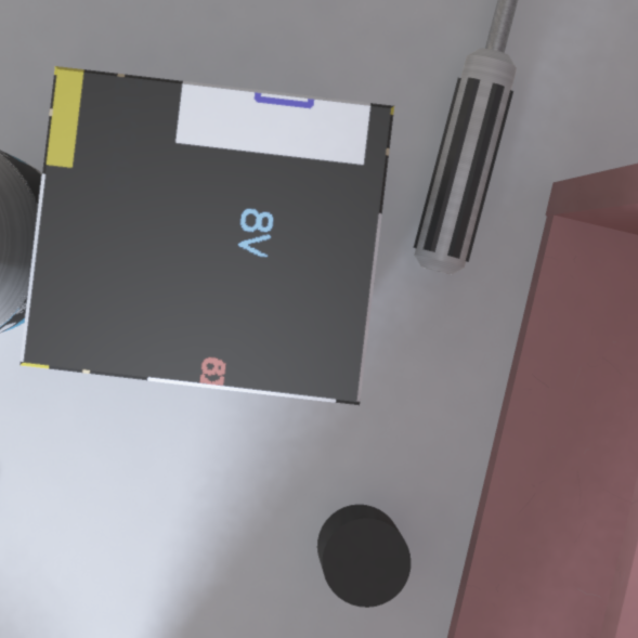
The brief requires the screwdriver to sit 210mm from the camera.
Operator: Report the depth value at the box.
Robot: The camera is 351mm from the box.
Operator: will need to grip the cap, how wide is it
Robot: 25mm
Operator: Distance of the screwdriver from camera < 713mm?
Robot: yes
